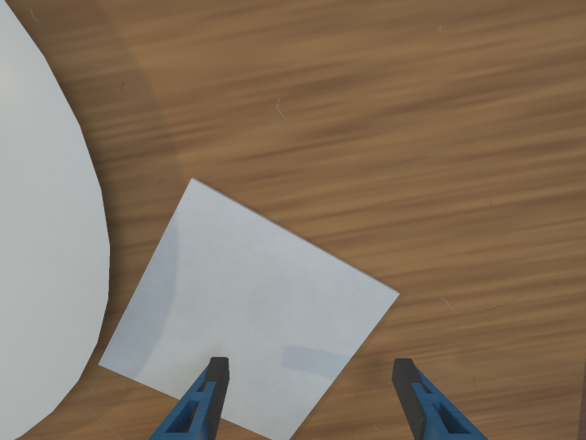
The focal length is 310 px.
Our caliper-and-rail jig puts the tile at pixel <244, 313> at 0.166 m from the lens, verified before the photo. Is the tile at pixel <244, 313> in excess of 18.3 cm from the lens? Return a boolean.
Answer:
false
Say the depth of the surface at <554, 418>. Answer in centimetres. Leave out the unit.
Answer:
19.3
